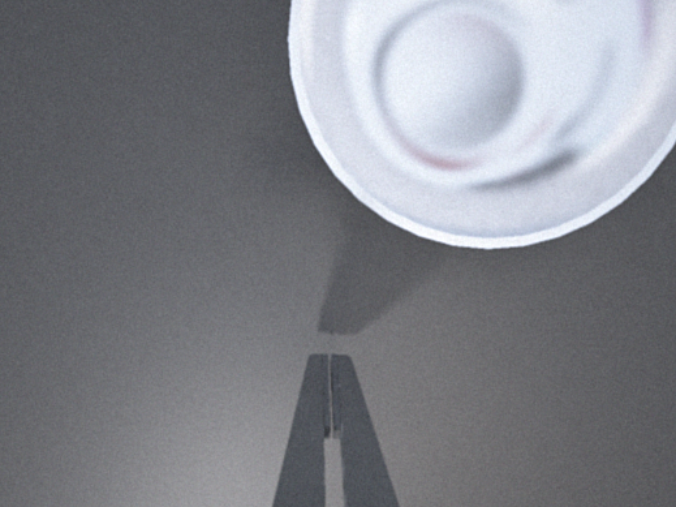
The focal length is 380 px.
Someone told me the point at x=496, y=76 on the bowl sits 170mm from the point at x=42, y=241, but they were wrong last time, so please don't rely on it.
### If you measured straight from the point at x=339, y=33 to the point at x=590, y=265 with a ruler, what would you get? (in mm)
138 mm

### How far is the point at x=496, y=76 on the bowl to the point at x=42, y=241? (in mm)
198 mm

